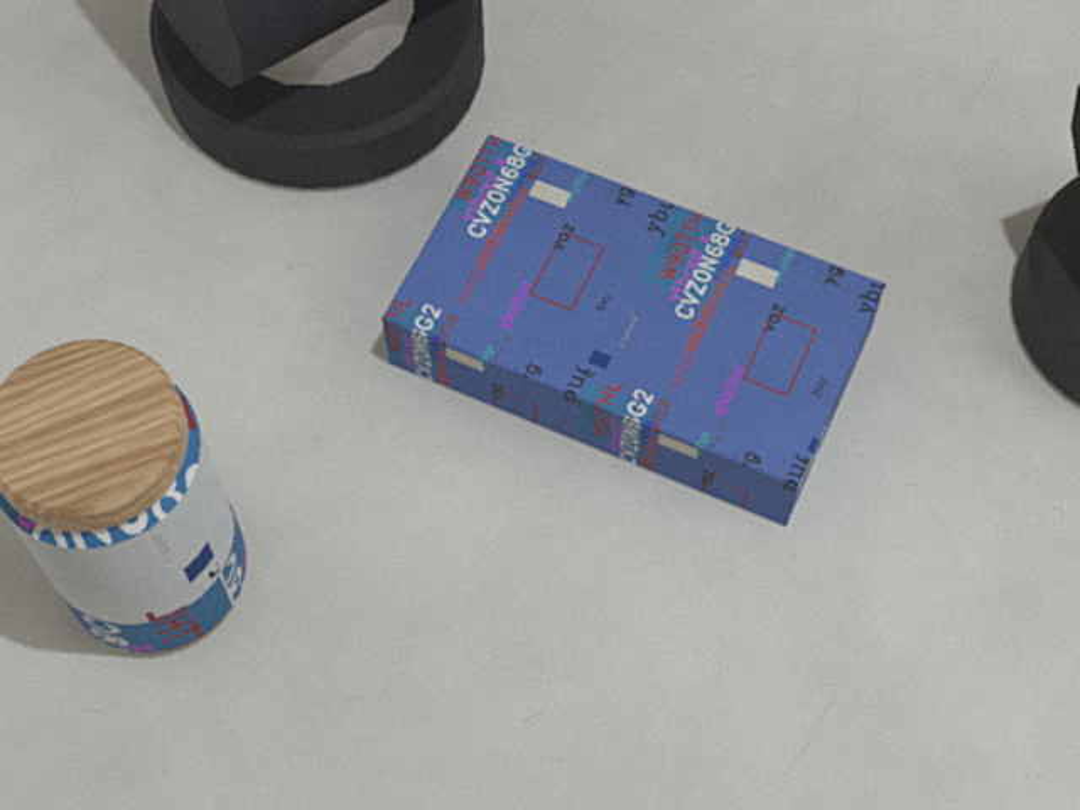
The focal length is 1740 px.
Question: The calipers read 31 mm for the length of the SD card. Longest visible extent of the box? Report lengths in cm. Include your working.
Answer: Depth ~ 65.0 cm
Opposite edges: (429, 238), (838, 406)
Size in pixels = sqrt((838 - 429)**2 + (406 - 238)**2) = 442 px
Real size = depth * size in pixels / focal length = 65.0 * 442 / 1740 = 16.5 cm
